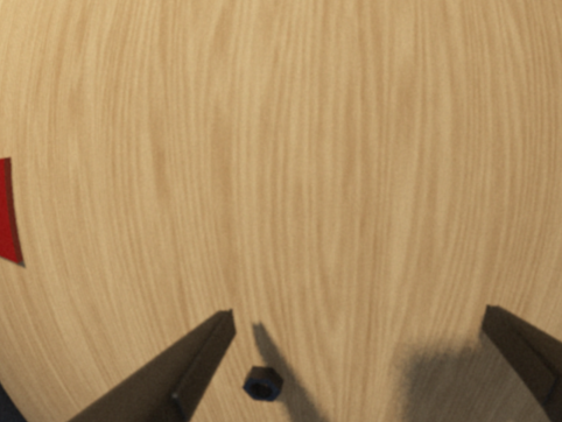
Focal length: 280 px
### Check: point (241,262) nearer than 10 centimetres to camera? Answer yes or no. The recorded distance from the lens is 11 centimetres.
No

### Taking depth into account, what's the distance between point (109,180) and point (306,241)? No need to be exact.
9 centimetres

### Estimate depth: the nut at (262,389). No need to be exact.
12 centimetres

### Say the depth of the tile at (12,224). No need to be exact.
13 centimetres

